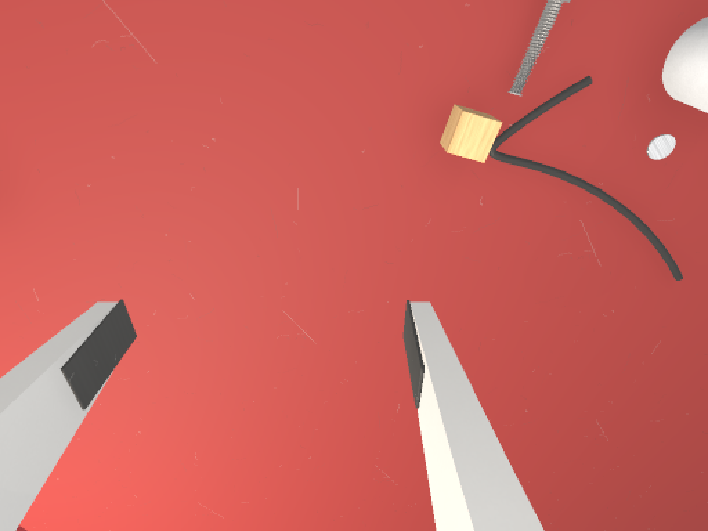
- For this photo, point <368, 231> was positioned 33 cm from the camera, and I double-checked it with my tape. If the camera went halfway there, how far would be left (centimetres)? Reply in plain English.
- It works out to 16.5 cm.
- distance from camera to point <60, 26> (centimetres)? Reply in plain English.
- That's 25.4 cm.
